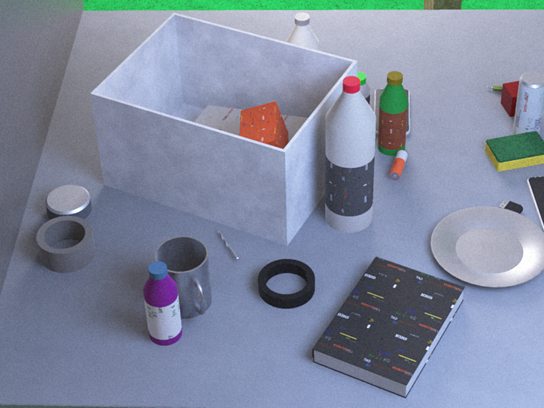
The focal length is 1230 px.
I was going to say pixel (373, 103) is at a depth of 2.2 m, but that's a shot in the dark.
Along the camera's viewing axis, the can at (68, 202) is 2.29 m out.
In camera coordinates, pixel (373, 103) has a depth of 2.56 m.
